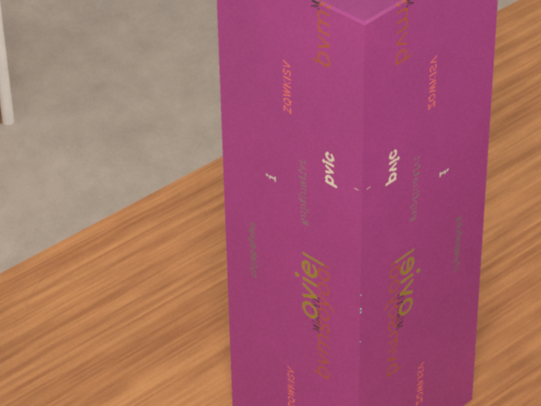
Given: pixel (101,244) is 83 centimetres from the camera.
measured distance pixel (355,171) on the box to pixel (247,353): 12 centimetres.
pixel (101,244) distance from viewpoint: 83 centimetres.
